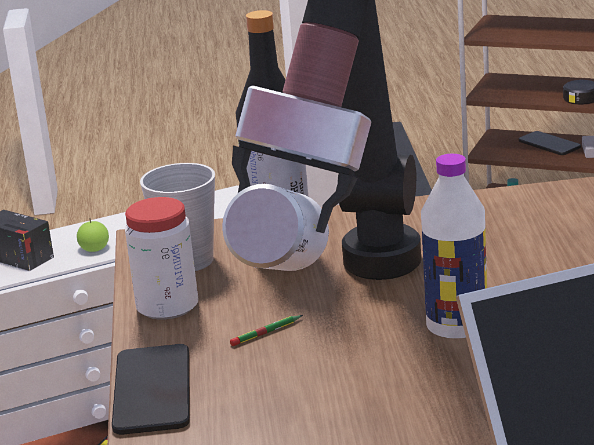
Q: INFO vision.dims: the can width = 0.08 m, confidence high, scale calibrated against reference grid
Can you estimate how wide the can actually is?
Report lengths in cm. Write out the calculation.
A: True size ≈ 8.0 cm (your figure)
There's nothing to calculate: the width is 8.0 cm.
